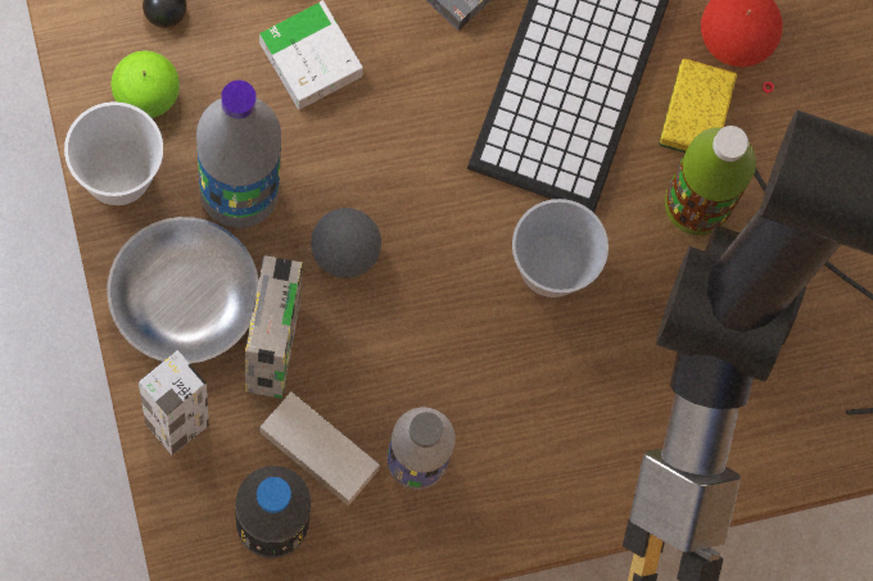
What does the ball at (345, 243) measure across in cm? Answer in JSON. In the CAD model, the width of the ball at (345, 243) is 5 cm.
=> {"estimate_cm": 5}
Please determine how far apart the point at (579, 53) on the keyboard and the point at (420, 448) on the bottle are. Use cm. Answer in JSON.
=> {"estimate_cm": 35}
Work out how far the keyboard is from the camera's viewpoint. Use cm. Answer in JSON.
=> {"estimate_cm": 226}
